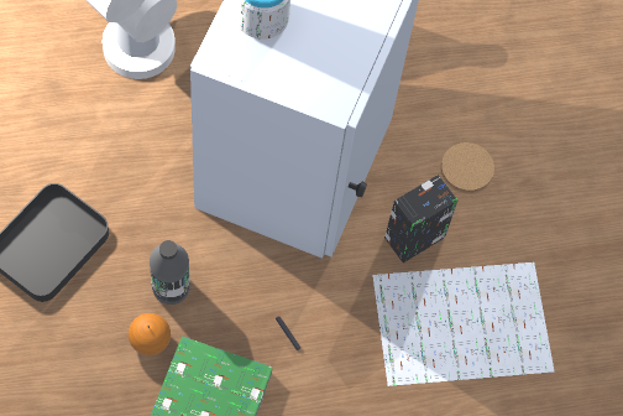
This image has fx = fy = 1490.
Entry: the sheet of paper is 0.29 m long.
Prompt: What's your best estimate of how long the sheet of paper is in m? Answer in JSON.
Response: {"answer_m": 0.29}

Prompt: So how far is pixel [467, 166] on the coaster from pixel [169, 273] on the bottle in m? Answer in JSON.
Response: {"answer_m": 0.62}

